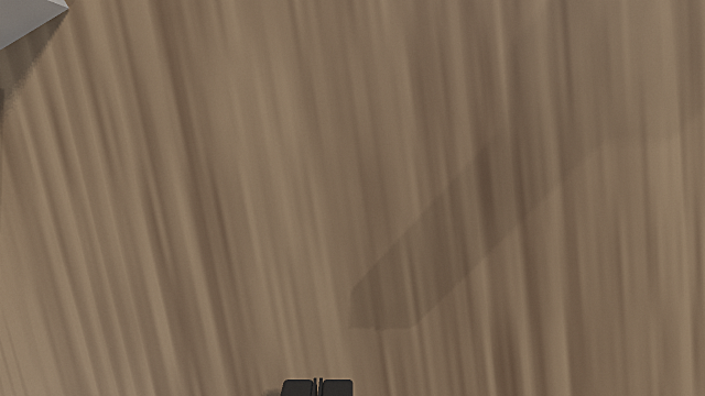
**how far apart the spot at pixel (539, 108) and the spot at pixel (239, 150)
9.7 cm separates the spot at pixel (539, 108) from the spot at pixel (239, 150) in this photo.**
9.7 cm

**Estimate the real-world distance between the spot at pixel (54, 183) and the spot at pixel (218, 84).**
approx. 6.4 cm

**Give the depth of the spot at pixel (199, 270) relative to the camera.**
approx. 16.3 cm

